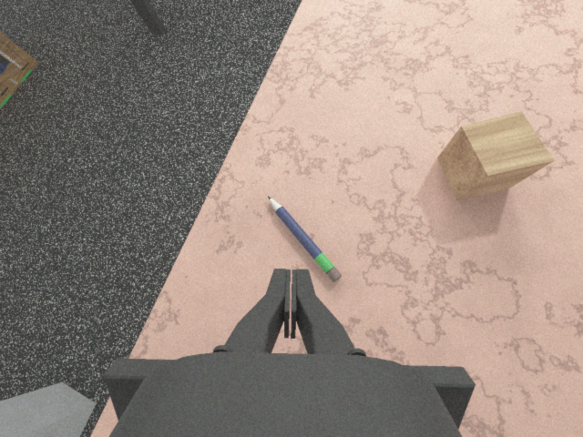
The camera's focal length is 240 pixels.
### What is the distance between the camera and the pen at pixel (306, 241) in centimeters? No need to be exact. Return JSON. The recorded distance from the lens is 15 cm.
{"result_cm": 15}

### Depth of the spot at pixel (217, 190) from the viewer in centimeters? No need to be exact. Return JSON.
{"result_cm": 18}

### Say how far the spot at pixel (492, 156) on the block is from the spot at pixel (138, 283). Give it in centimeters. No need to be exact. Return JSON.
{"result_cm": 112}

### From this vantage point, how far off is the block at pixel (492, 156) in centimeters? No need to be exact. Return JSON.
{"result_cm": 12}

